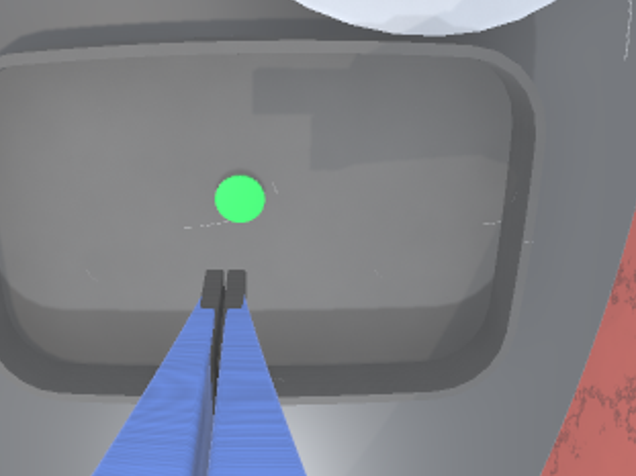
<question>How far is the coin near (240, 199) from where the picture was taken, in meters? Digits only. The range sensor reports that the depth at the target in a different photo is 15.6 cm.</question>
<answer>0.26</answer>
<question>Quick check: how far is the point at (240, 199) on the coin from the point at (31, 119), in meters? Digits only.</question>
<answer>0.097</answer>
